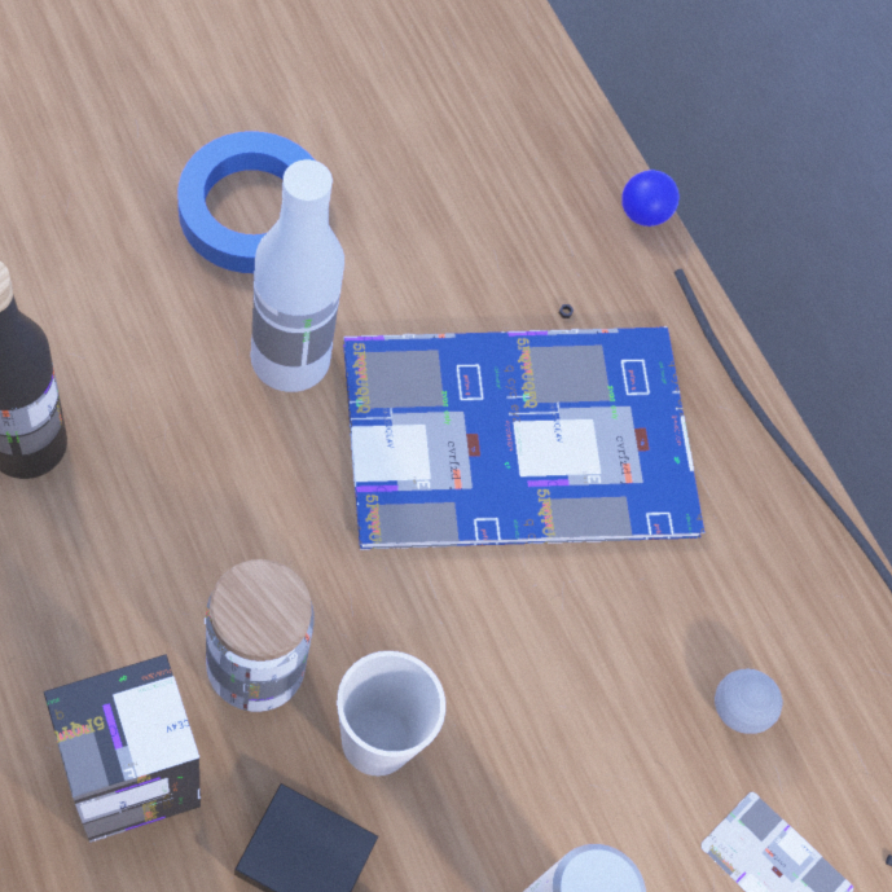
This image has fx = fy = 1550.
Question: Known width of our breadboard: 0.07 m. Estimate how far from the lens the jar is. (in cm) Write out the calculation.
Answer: Actual size ≈ 6.5 cm
Edges: (206, 635), (311, 635)
Size in the image = 311 - 206 = 105 px
Depth = focal length · actual size / size in the image = 1550 · 6.5 / 105 = 96.0 cm
